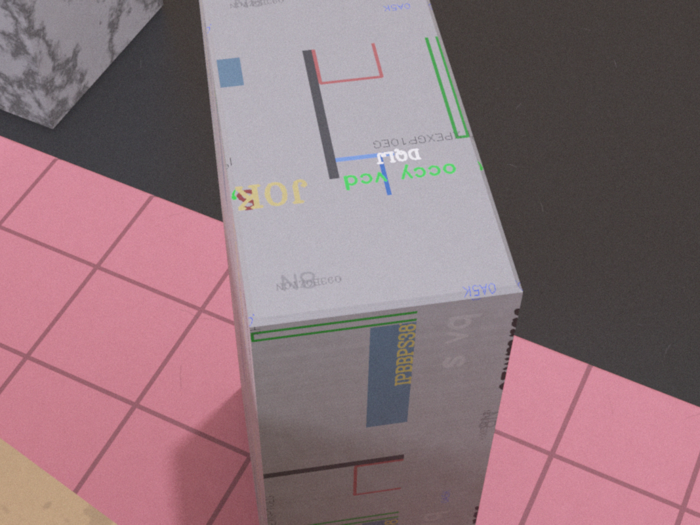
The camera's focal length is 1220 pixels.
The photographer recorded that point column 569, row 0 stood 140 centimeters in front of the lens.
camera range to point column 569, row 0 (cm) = 140
